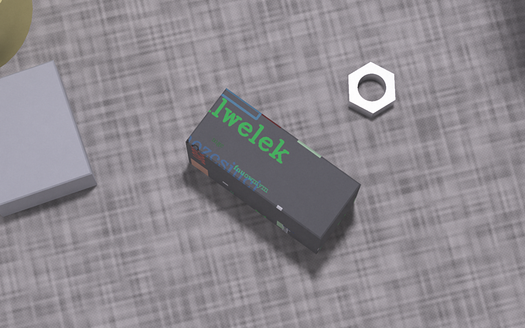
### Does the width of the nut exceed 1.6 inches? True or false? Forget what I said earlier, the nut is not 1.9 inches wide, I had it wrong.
false

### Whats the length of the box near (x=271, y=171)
3.7 inches

